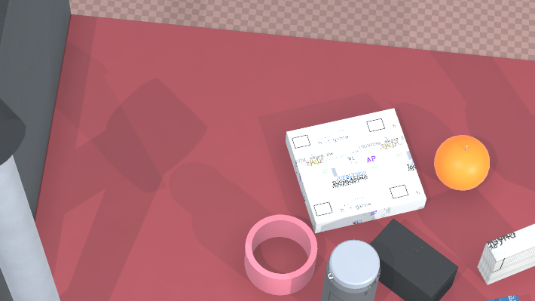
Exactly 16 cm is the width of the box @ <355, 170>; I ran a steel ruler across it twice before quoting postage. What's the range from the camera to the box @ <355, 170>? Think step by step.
Actual size = 16.0 cm, as given
Endpoints: (299, 182), (411, 156)
Size in pixels = √((411 − 299)² + (182 − 156)²) = 115 px
Focal length ≈ 1520 px
Depth = focal length × actual size / size in pixels = 1520 × 16.0 / 115 = 211.5 cm
